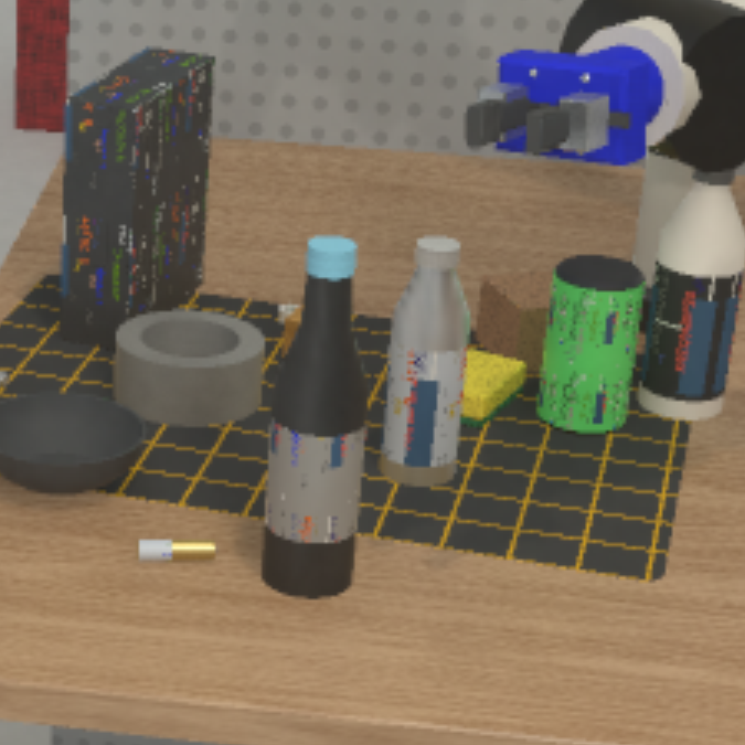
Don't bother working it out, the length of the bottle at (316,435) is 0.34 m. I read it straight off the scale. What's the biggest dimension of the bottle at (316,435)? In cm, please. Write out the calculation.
Real size ≈ 34.0 cm (from the question)
There's nothing to calculate: the length is 34.0 cm.
